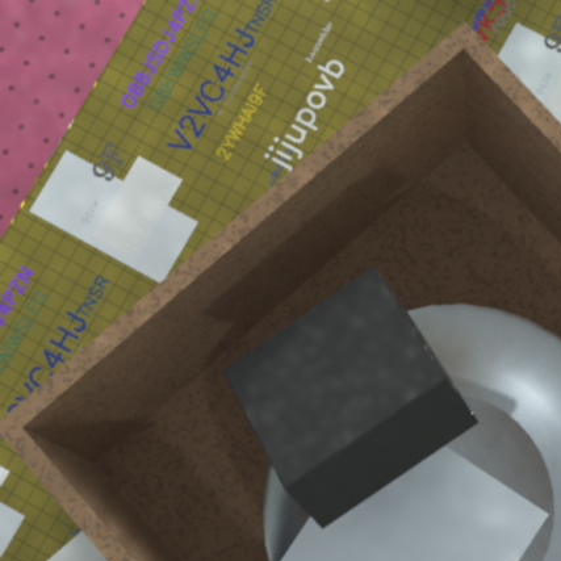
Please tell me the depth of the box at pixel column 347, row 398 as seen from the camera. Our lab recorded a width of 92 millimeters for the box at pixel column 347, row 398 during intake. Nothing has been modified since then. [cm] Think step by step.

Real span = 9.2 cm (as stated)
Edges: (265, 454), (427, 343)
Span in the image = √((427 - 265)² + (454 - 343)²) = 196 px
Focal length ≈ 1830 px
Depth = focal length · real span / span in the image = 1830 · 9.2 / 196 = 85.9 cm
